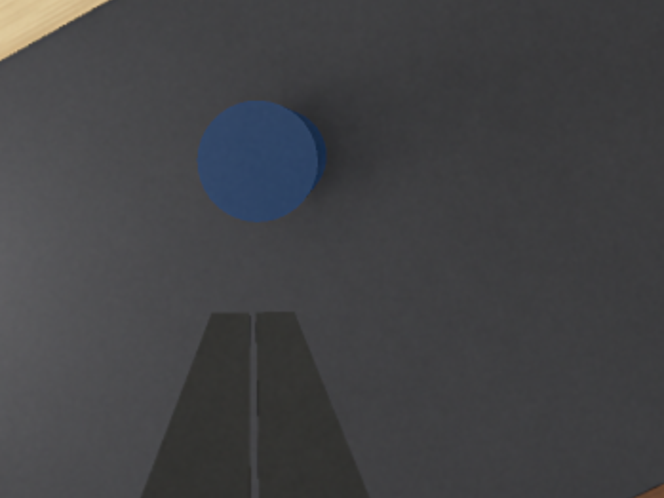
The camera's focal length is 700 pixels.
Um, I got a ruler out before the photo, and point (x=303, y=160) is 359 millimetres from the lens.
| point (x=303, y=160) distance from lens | 359 millimetres |
